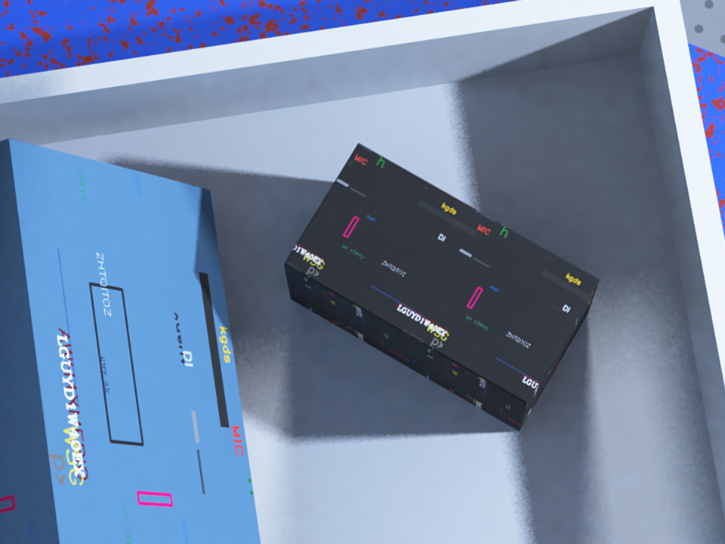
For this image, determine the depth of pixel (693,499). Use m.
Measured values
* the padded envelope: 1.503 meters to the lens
1.158
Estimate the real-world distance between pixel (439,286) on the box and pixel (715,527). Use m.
0.175
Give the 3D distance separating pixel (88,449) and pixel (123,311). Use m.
0.072
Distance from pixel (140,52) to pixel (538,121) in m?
0.192
